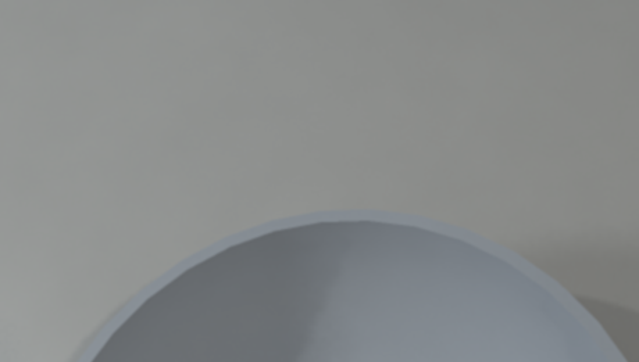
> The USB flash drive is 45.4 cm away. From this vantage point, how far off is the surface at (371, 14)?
26.6 cm
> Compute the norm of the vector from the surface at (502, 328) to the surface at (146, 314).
8.3 cm
